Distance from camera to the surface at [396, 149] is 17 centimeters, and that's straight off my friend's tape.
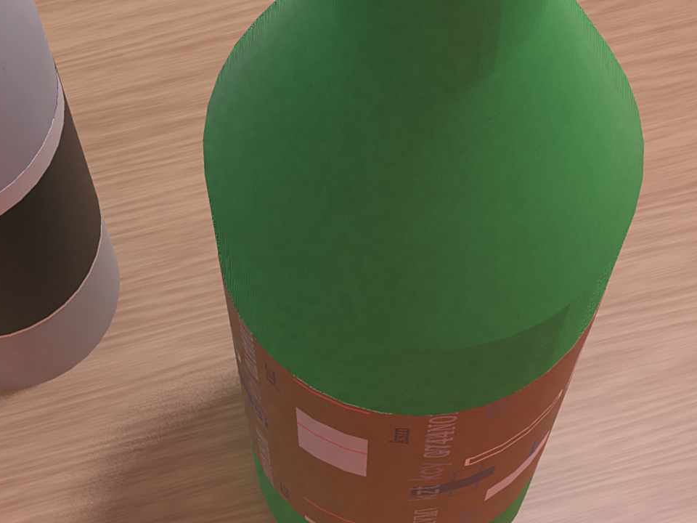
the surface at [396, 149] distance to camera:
17 centimeters
